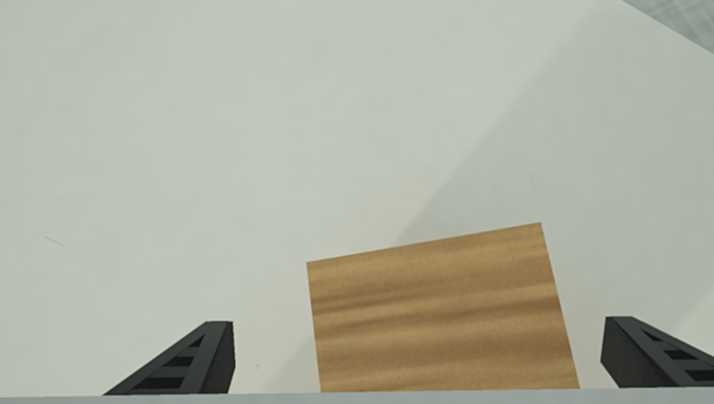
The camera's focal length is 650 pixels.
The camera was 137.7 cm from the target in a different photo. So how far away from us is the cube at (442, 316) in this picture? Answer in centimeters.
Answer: Depth: 15.3 cm.
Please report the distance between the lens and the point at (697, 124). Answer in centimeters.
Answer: Close to 21.6 cm.
